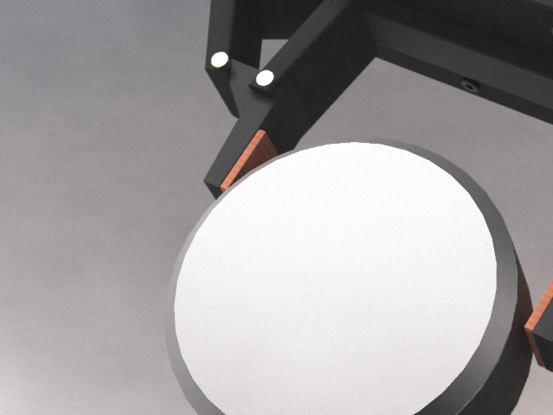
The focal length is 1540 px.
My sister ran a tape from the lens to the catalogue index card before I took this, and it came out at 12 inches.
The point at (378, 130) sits 34.7 inches from the camera.
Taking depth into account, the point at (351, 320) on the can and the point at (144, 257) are 17.8 inches apart.
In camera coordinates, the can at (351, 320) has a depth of 13.8 inches.
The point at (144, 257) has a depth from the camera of 31.3 inches.
